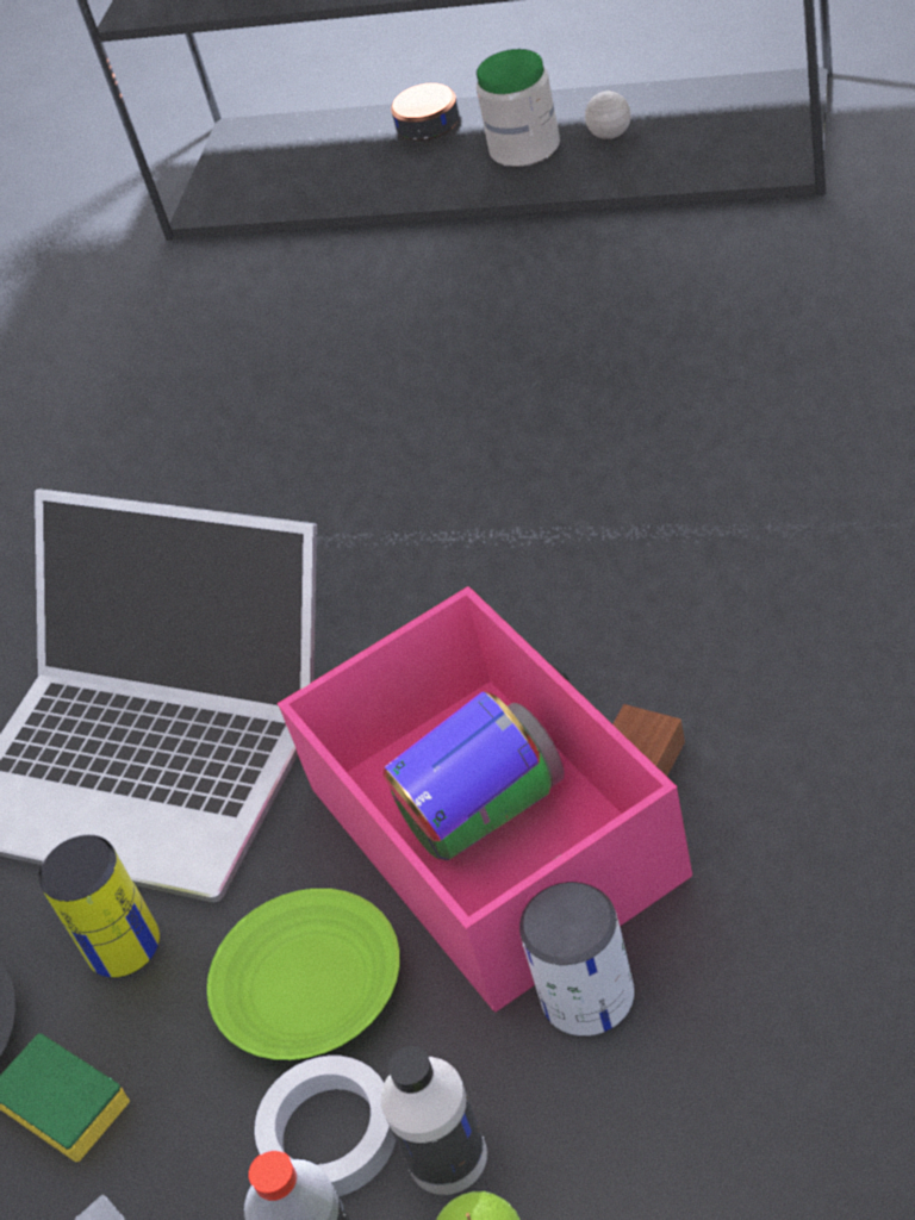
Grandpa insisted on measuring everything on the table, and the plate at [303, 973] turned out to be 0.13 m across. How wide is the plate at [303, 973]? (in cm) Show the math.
Physical size ≈ 13.0 cm (given)
Answer: 13.0 cm
